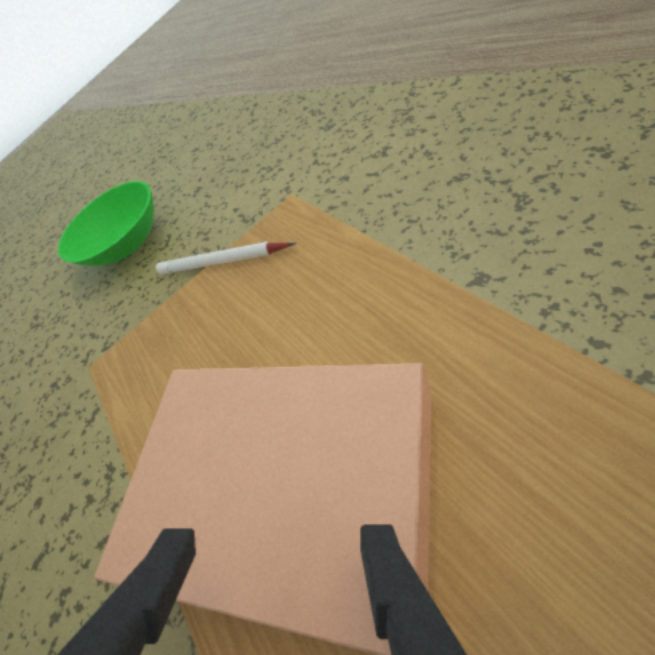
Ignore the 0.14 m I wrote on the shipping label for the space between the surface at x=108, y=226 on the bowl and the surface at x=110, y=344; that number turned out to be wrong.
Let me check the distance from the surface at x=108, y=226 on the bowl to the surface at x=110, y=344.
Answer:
0.154 m
